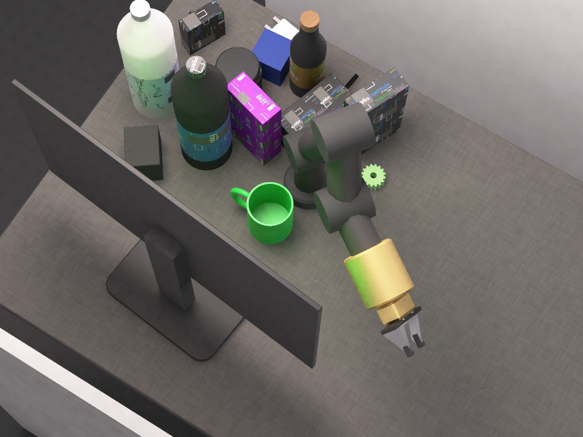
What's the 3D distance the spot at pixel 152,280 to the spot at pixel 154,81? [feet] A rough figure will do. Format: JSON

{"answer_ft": 1}

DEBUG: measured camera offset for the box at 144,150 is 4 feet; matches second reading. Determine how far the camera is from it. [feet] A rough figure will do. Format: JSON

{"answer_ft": 4}

